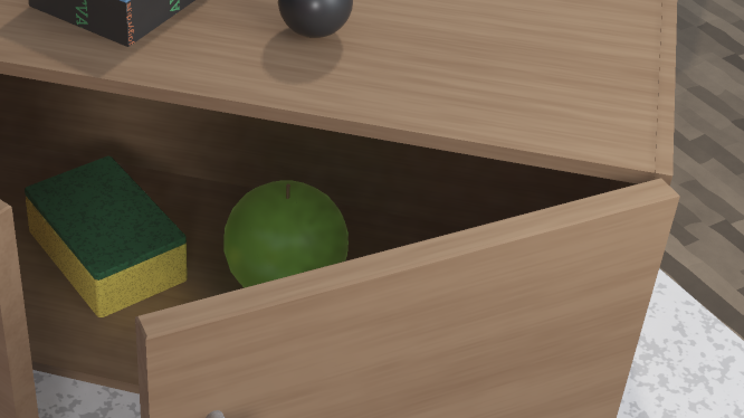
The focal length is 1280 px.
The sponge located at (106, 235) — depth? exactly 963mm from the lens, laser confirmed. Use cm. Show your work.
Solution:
Distance from the camera ≈ 96.3 cm (given)
There's nothing to calculate: the depth is 96.3 cm.
